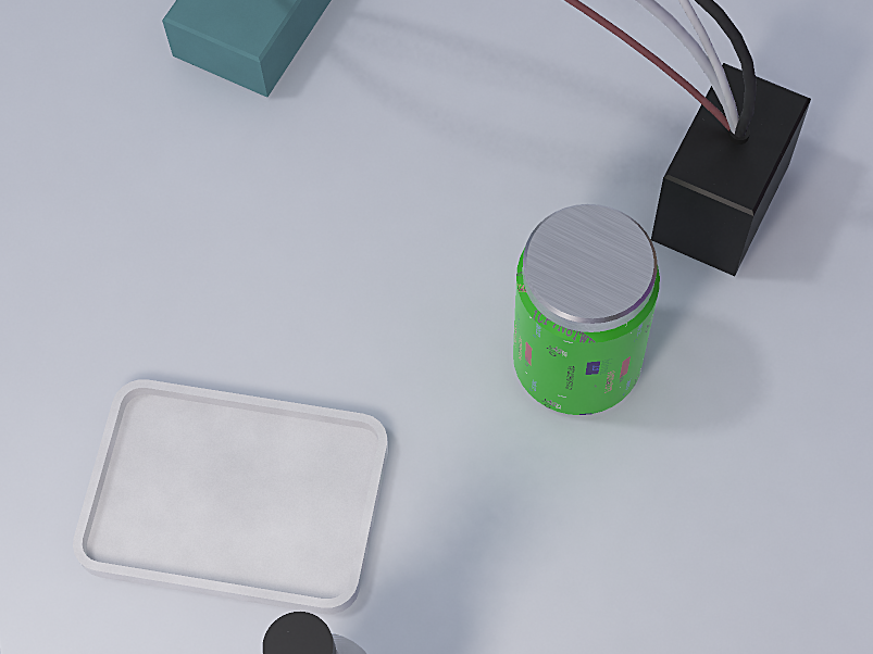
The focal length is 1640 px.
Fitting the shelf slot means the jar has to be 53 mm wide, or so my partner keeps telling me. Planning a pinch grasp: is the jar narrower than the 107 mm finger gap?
Yep
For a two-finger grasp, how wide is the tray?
166 mm
